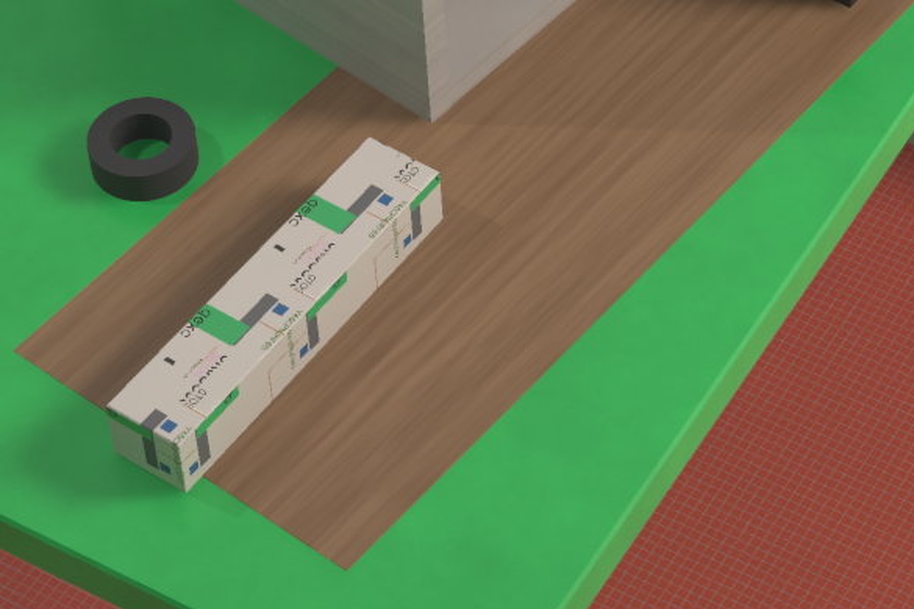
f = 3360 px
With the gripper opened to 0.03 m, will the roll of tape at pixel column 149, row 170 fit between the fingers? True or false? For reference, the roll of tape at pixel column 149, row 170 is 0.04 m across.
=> False
